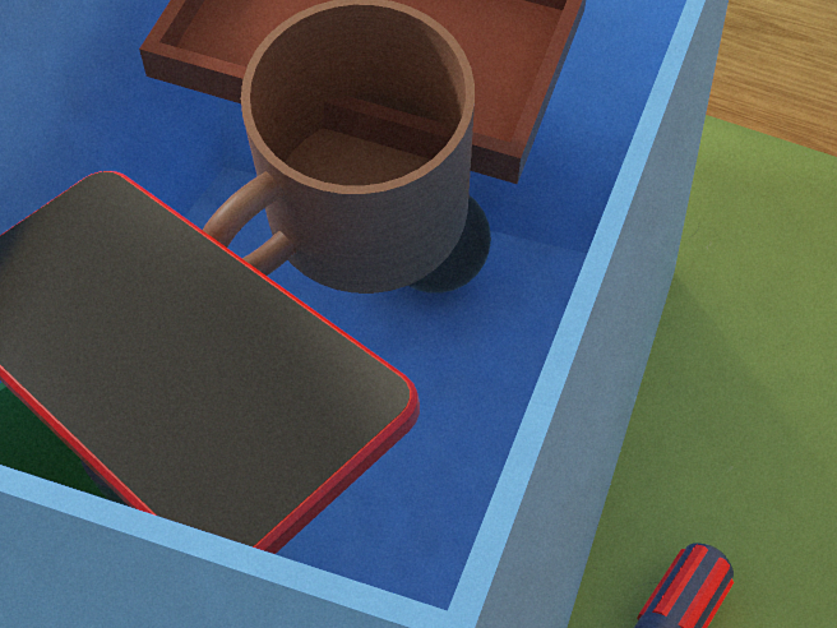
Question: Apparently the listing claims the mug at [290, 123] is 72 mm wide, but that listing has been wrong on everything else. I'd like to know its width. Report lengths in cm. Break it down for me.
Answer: Depth: about 41.6 cm
Endpoints: (243, 115), (468, 175)
Apparent span = sqrt((468 - 243)^2 + (175 - 115)^2) = 233 px
Focal length: about 1250 px
Actual span = depth * apparent span / focal length = 41.6 * 233 / 1250 = 7.8 cm
